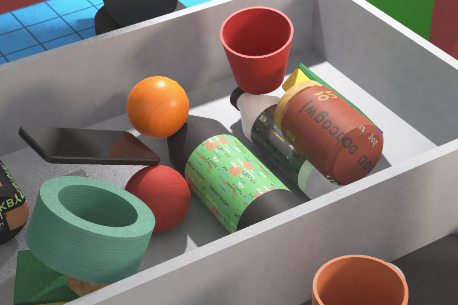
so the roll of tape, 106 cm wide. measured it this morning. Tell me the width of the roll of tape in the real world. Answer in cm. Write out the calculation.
106 cm can't be right, so I'll go by the picture.
Depth ≈ 82.8 cm
Edges: (33, 211), (145, 248)
Size in the image = √((145 - 33)² + (248 - 211)²) = 118 px
Focal length ≈ 920 px
True size = depth × size in the image / focal length = 82.8 × 118 / 920 = 10.6 cm
